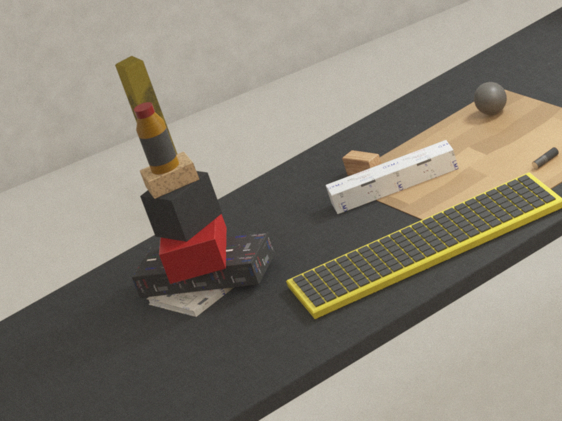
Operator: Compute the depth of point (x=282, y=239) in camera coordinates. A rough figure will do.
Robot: Roughly 3.5 metres.
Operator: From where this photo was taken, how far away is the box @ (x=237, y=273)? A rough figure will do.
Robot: Roughly 3.3 metres.
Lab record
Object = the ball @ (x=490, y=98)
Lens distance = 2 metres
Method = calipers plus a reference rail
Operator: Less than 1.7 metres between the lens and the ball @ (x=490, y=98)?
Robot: No.
